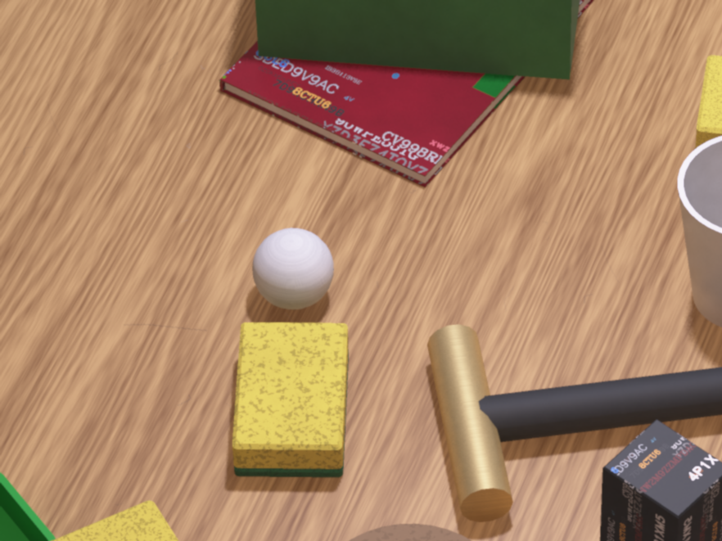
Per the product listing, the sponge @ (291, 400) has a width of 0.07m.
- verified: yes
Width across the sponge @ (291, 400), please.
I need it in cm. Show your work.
Actual span ≈ 7.0 cm (your figure)
So the width is 7.0 cm.
